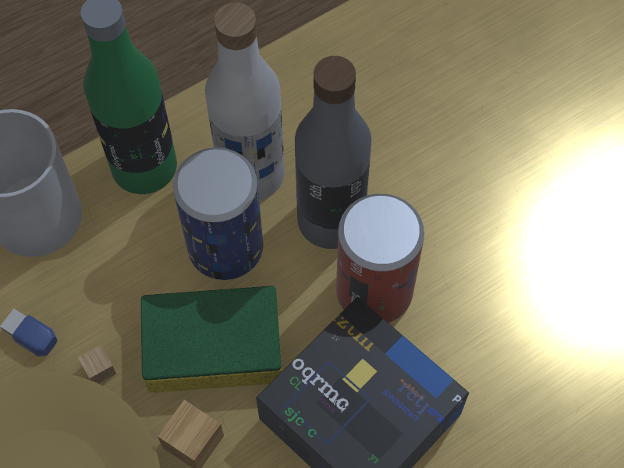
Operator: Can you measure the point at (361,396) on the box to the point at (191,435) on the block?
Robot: Around 5.4 inches.
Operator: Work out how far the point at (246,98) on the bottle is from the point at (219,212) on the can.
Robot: Approximately 3.6 inches.
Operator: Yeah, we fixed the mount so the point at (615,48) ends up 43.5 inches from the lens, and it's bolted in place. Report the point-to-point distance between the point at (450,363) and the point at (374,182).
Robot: Straight line: 7.1 inches.
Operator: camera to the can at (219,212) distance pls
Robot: Depth: 35.3 inches.
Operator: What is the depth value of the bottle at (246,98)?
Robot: The camera is 35.3 inches from the bottle at (246,98).
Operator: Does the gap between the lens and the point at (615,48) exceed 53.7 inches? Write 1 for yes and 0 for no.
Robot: 0
